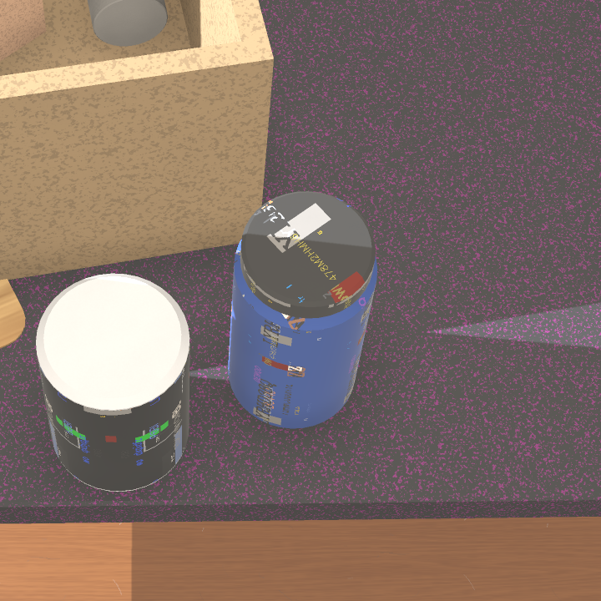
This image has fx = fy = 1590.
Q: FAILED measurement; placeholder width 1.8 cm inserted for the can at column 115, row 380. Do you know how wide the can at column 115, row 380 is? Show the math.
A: Distance ~ 76.7 cm
Endpoints: (42, 382), (189, 382)
Apparent size = 189 - 42 = 147 px
Physical size = distance * apparent size / focal length = 76.7 * 147 / 1590 = 7.1 cm
